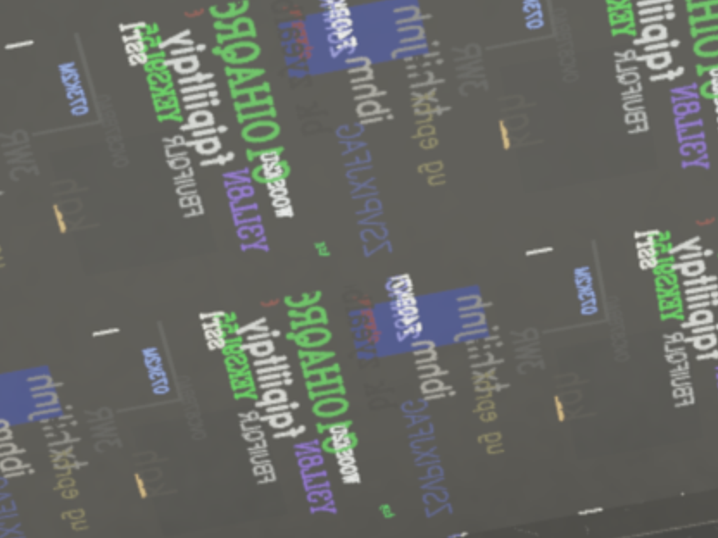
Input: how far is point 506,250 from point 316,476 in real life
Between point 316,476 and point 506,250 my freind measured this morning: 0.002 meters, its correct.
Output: Roughly 0.073 meters. The 0.002 meters figure must have the wrong number or unit.
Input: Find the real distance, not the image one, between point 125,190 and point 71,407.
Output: 0.063 meters
